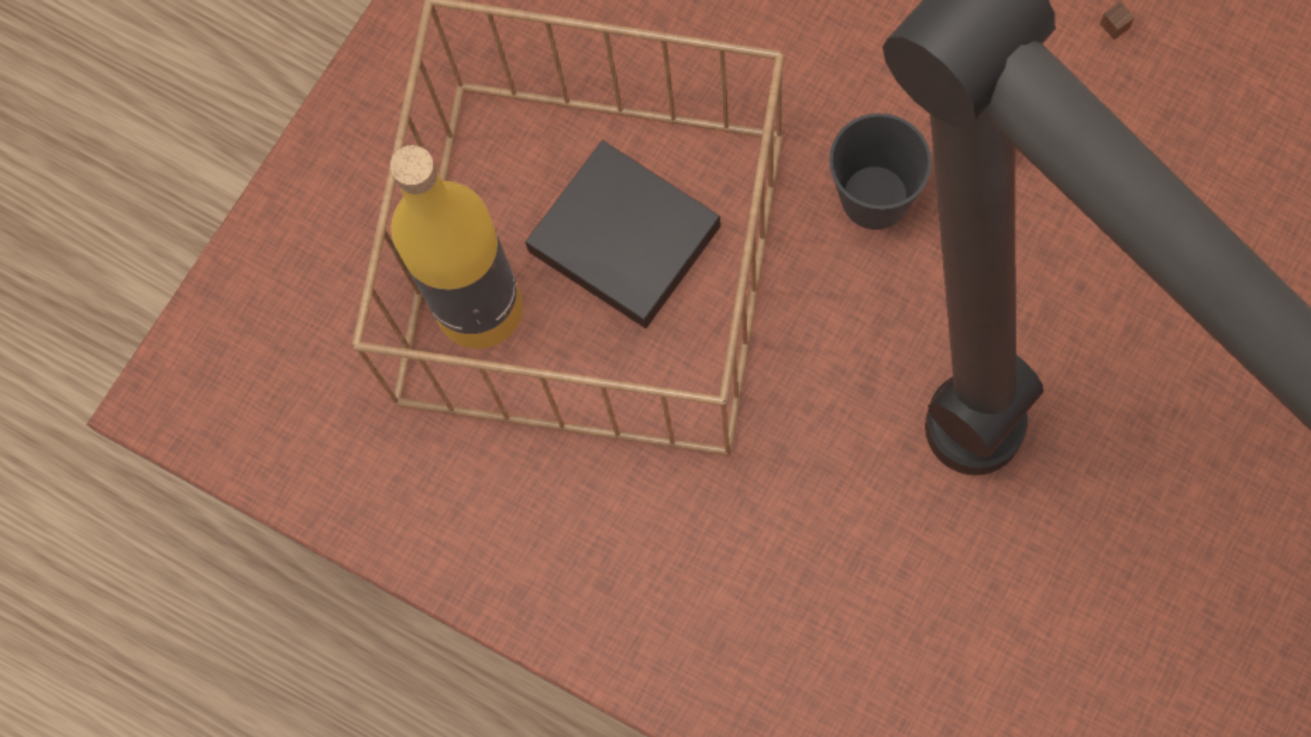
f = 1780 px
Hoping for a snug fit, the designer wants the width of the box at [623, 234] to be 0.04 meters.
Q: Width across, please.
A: 0.13 meters
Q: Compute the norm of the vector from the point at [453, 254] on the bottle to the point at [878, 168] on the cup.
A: 0.42 meters
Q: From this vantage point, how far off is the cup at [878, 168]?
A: 1.61 meters
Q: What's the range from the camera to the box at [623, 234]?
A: 1.56 meters
